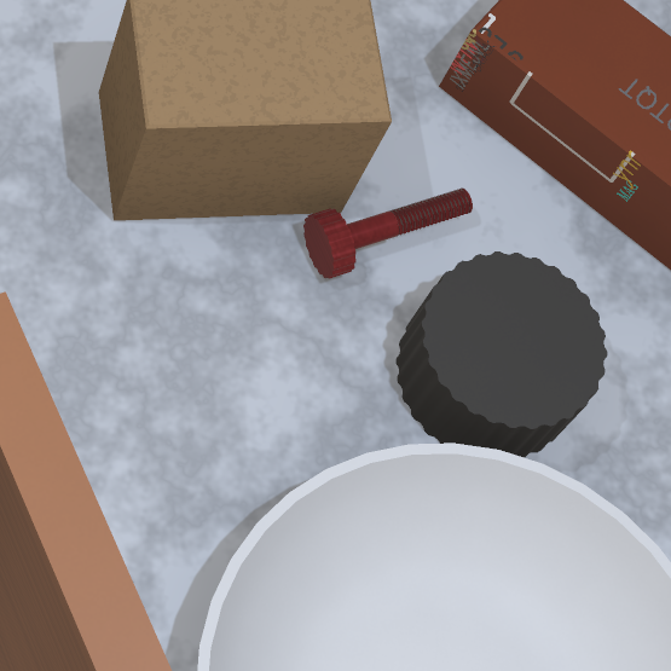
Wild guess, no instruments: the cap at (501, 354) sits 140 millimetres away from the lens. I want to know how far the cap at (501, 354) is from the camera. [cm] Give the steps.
True size ≈ 5.1 cm
Endpoints: (424, 300), (576, 414)
Apparent size = √((576 − 424)² + (414 − 300)²) = 190 px
Focal length ≈ 2330 px
Distance = focal length × true size ÷ apparent size = 2330 × 5.1 ÷ 190 = 62.5 cm
